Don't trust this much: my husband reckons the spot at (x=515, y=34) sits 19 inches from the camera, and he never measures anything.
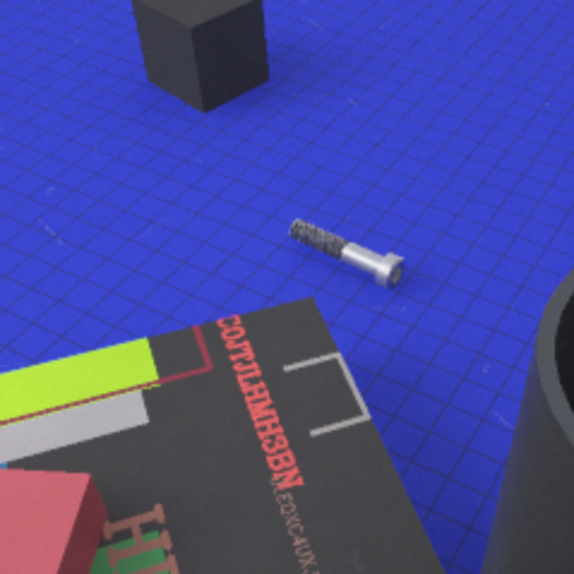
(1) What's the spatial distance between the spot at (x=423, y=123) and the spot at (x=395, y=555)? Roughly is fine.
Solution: 9 inches
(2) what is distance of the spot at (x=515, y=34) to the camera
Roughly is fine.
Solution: 17 inches
